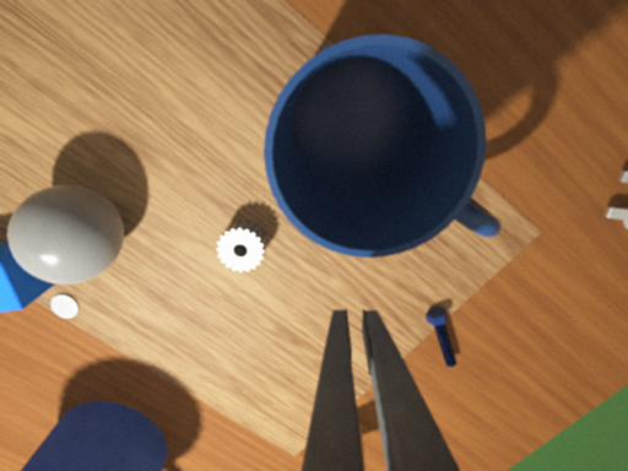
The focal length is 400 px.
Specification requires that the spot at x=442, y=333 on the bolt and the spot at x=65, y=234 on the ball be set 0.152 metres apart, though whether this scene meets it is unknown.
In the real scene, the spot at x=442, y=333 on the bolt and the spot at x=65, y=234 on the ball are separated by 0.234 metres, point to point.
